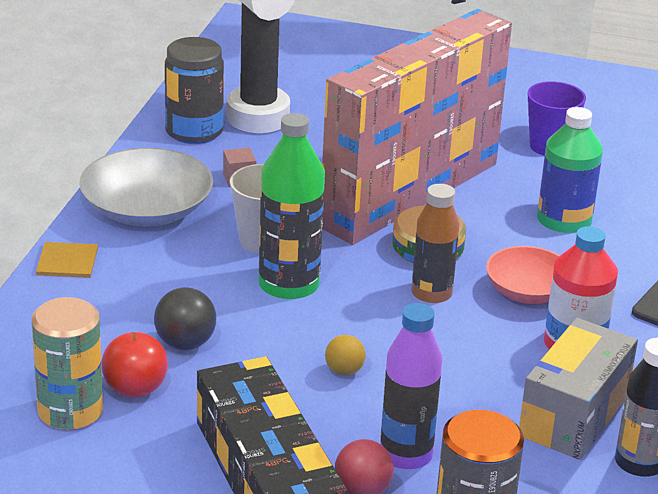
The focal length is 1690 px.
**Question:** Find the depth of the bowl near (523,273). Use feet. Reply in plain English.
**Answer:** Approximately 6.4 feet.

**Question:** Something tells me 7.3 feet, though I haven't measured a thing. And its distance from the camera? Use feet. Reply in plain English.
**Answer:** About 6.4 feet from the camera.

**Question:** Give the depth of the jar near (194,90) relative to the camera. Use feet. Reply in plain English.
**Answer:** It's roughly 7 feet from the lens.

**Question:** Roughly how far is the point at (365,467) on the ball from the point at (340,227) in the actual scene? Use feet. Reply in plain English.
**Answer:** Approximately 1.5 feet.

